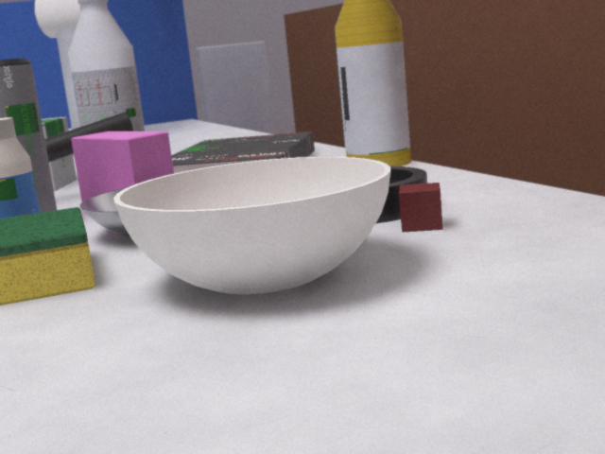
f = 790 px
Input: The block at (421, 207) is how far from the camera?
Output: Estimated at 500 mm.
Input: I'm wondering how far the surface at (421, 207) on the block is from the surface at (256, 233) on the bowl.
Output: About 169 mm apart.
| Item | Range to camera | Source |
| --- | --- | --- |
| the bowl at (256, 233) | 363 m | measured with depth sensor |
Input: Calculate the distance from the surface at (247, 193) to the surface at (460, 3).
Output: roughly 658 mm
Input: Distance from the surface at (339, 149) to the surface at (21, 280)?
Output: Looks like 532 mm.
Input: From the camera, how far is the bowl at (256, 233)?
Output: I think there's been a mix-up: it looks like 363 mm, not 363 m.
